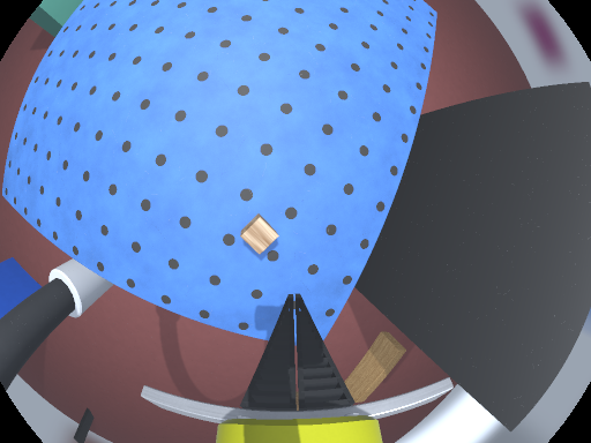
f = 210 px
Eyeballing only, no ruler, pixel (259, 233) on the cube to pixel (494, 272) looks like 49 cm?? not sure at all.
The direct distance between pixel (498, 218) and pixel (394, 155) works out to 38 cm.
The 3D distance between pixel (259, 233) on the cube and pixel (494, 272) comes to 52 cm.
